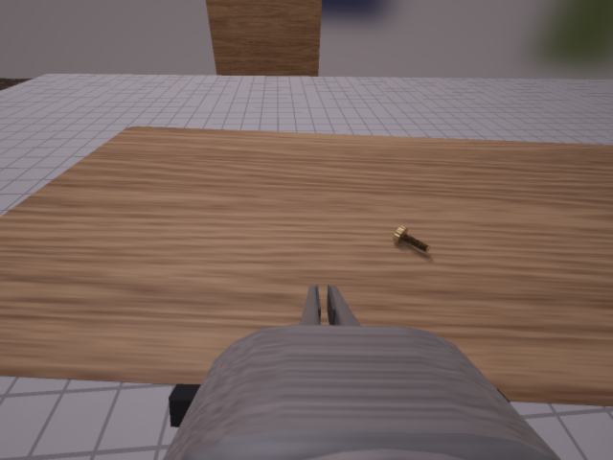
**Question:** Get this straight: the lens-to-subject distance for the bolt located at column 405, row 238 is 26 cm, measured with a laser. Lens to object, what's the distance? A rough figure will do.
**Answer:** 26 cm.

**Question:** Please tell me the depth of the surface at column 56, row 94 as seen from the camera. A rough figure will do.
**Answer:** ~60 cm.

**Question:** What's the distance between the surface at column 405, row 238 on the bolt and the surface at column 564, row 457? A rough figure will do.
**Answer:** ~16 cm.

